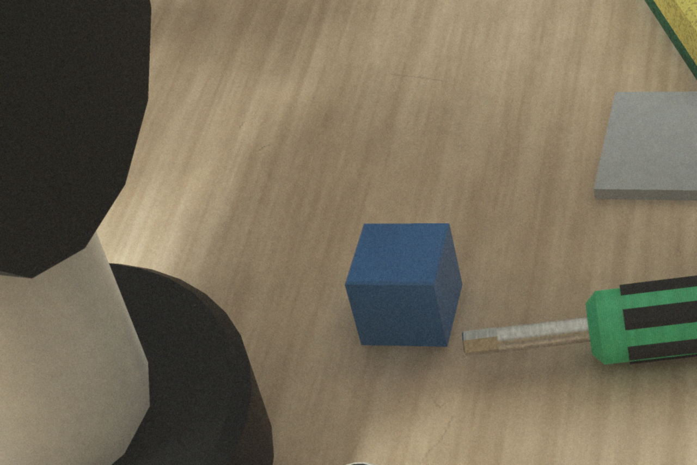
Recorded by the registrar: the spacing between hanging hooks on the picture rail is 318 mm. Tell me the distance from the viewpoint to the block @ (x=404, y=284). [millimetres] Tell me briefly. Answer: 483 mm or so.
